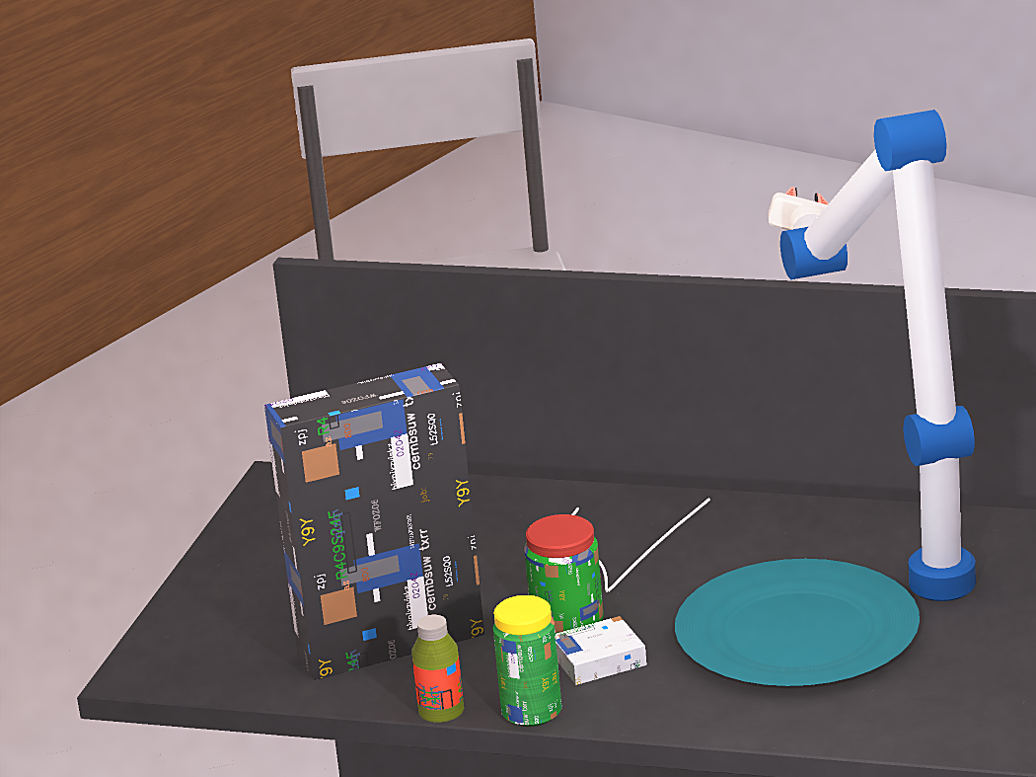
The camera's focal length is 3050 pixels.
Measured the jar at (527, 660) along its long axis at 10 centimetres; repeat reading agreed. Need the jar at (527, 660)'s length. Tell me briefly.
10 centimetres.
